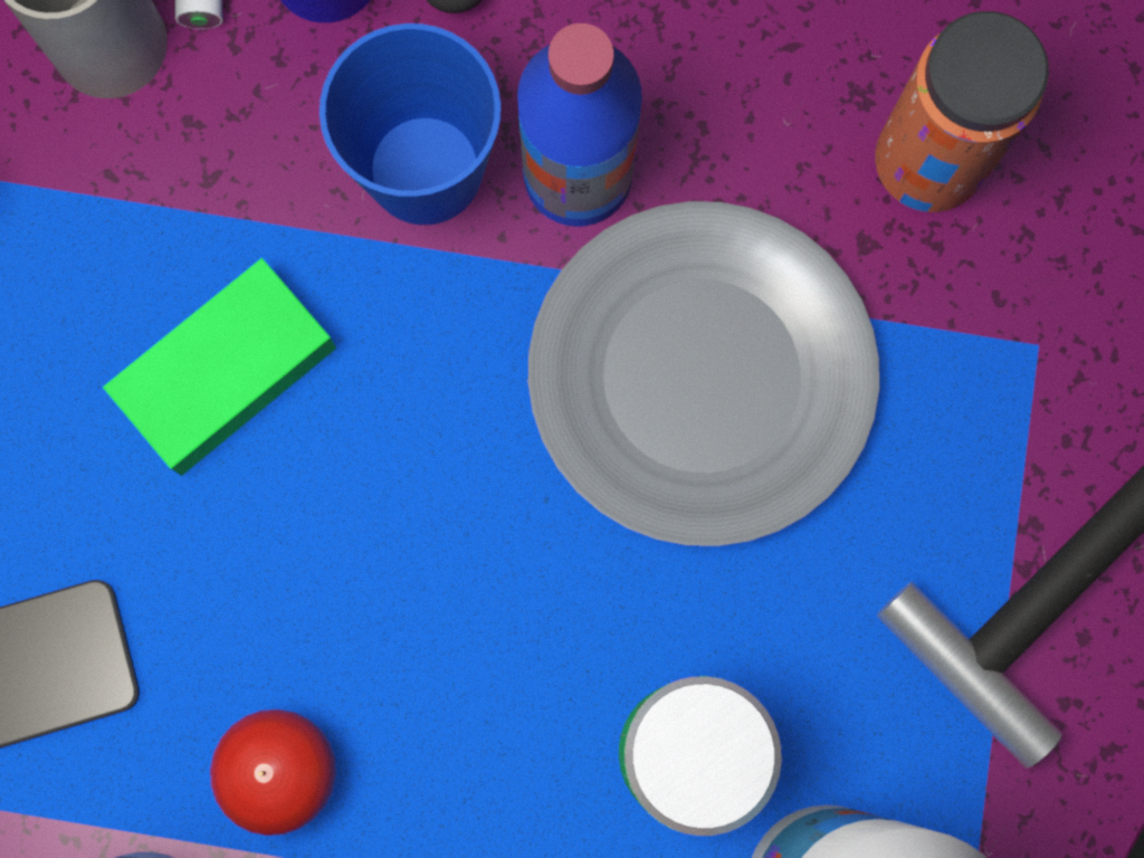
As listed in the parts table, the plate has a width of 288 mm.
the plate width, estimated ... 288 mm
